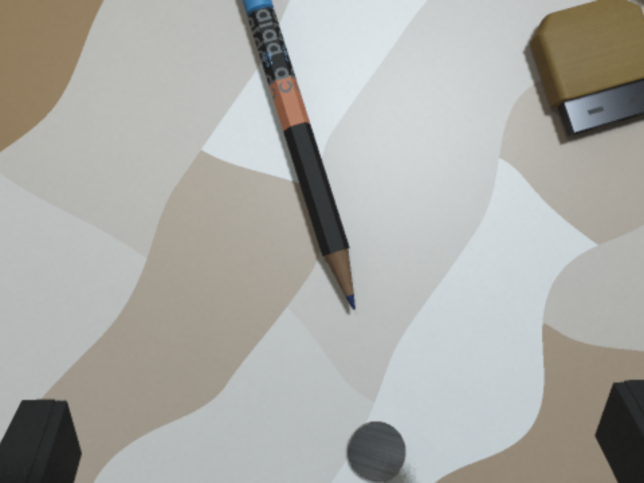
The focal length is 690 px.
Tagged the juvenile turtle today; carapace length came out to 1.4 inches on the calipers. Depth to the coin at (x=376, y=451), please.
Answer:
In camera coordinates, the coin at (x=376, y=451) has a depth of 8.5 inches.
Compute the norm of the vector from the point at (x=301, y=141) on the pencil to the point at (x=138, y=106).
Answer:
Measured in 3D, the distance from the point at (x=301, y=141) on the pencil to the point at (x=138, y=106) is 2.1 inches.
